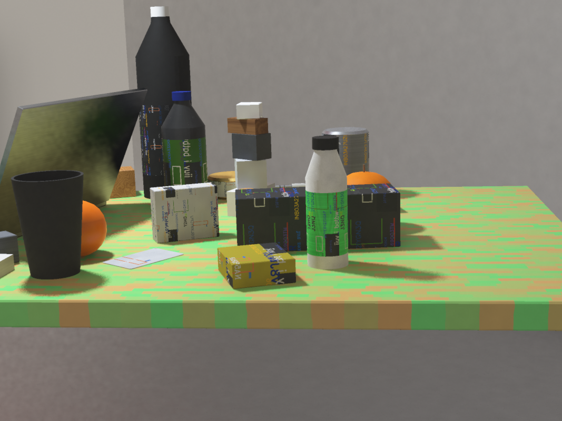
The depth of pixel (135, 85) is 608.6 cm.
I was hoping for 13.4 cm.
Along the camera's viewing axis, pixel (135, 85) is 608.6 cm out.
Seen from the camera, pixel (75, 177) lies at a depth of 99.8 cm.
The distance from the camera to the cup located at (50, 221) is 99 cm.
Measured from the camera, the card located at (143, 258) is 108.7 cm away.
